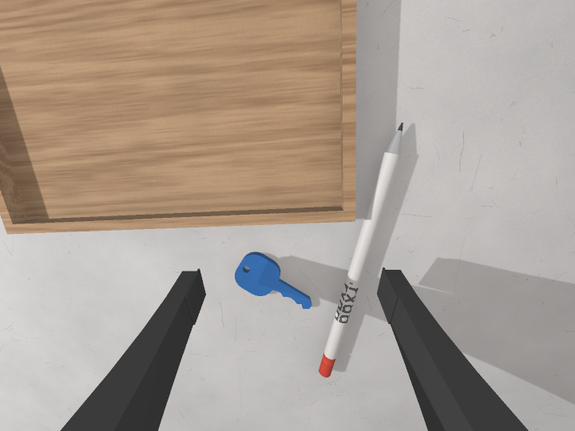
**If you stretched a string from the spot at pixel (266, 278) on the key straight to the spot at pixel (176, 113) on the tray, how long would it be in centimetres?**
9.3 centimeters

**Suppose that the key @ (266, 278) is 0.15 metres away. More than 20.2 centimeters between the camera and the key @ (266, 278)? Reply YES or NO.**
NO

